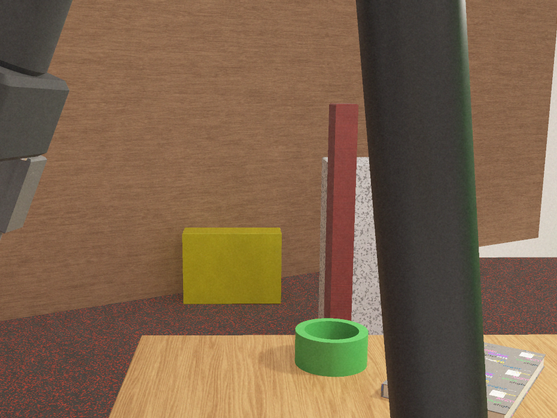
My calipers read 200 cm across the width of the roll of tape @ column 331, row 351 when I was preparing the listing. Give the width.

Roughly 10 cm. The 200 cm figure must have the wrong number or unit.

